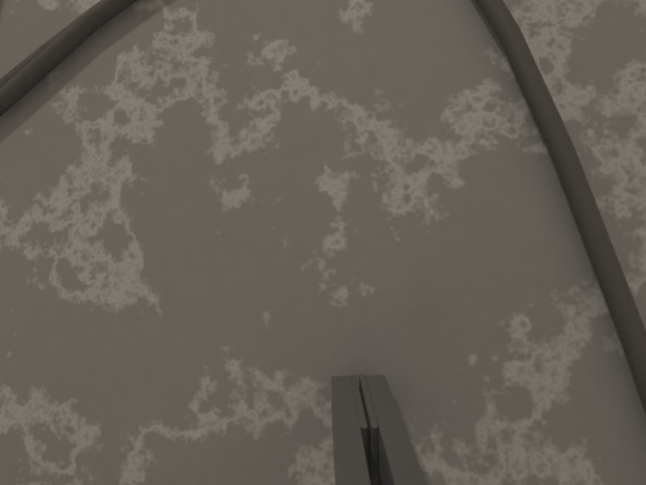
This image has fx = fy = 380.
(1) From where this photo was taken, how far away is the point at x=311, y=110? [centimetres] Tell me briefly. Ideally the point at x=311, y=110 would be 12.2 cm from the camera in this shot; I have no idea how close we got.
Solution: Its depth is about 12.7 cm.
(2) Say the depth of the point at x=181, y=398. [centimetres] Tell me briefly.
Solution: Approximately 12.2 cm.
